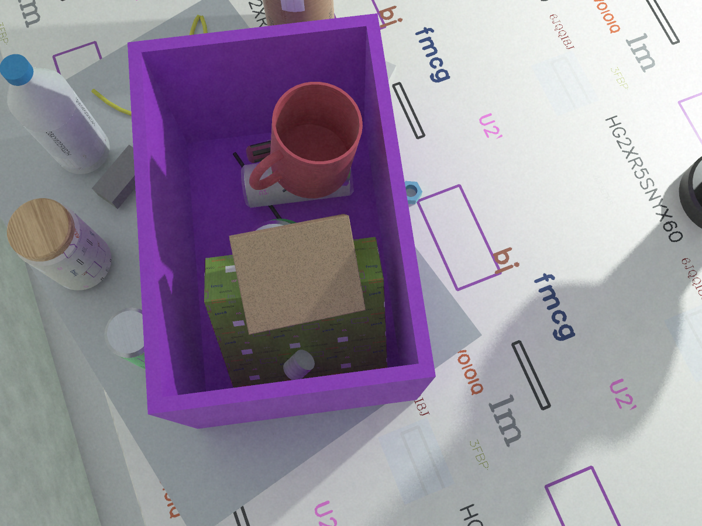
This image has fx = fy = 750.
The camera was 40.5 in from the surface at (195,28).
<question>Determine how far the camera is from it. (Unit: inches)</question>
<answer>40.5 in</answer>
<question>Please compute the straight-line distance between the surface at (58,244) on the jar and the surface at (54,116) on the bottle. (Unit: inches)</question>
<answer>5.8 in</answer>
